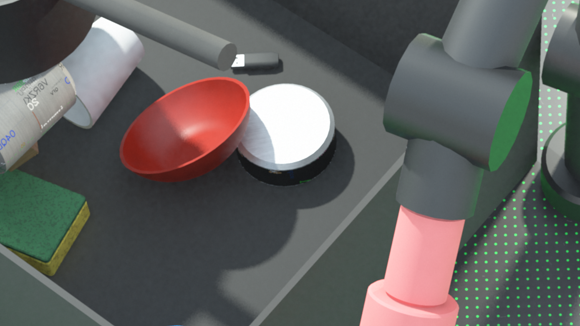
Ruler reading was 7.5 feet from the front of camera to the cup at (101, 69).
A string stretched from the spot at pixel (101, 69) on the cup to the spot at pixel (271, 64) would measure 0.6 feet.
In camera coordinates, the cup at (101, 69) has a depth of 7.5 feet.
